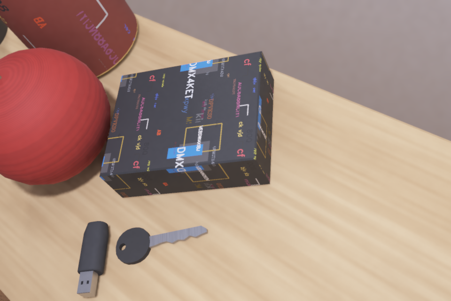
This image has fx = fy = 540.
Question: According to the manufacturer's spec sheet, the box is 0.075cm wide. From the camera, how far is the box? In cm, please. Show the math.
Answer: 0.075cm can't be right, so I'll go by the picture.
Real size ≈ 9.3 cm
Opposite edges: (109, 132), (272, 117)
Size in pixels = √((272 − 109)² + (132 − 117)²) = 164 px
Distance from the camera = focal length × real size / size in pixels = 540 × 9.3 / 164 = 30.6 cm
